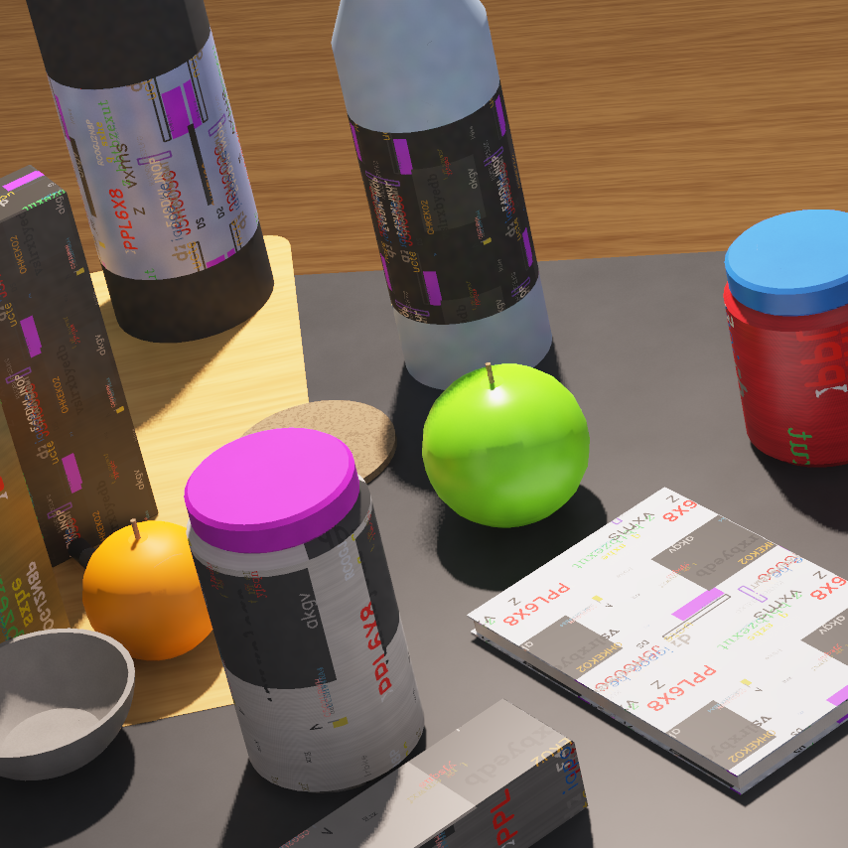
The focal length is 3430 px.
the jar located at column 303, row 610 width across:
8 centimetres
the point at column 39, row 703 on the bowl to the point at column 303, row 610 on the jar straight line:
20 centimetres
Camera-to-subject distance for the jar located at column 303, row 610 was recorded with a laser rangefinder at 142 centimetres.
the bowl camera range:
157 centimetres
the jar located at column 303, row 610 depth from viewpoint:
142 centimetres
